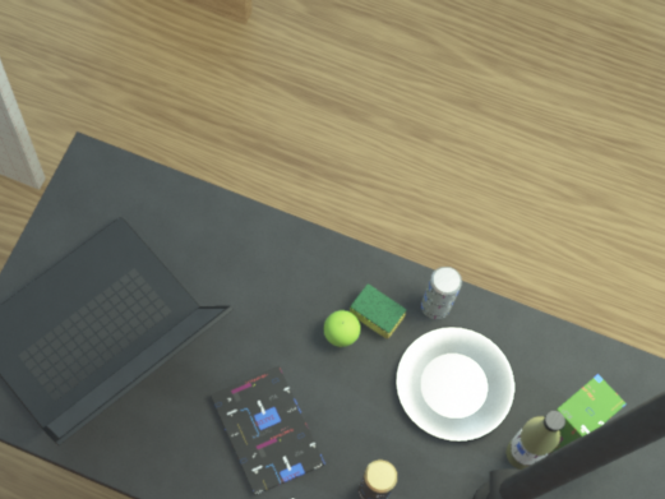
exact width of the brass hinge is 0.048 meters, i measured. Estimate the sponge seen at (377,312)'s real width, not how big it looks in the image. approximately 0.08 meters
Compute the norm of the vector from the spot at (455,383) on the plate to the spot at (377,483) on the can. approximately 0.29 meters
